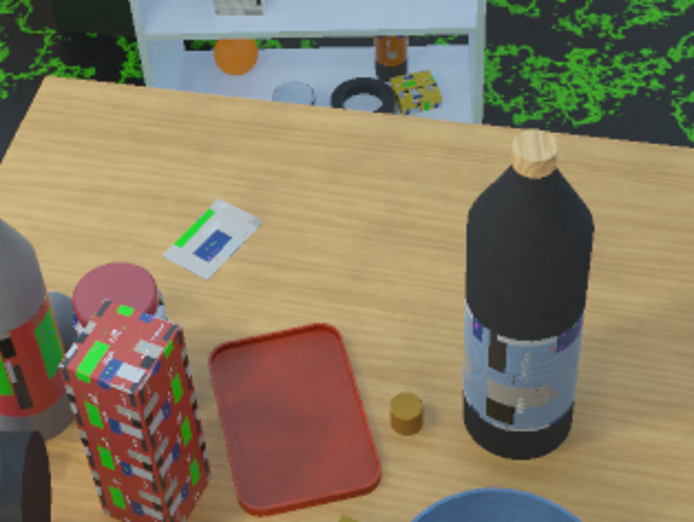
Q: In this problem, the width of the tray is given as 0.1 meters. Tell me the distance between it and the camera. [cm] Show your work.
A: True size = 10.0 cm (given)
Edge pixels: (223, 434), (361, 404)
Size in the image = sqrt((361 - 223)^2 + (434 - 404)^2) = 141 px
Focal length ≈ 1470 px
Depth = focal length * true size / size in the image = 1470 * 10.0 / 141 = 104.3 cm
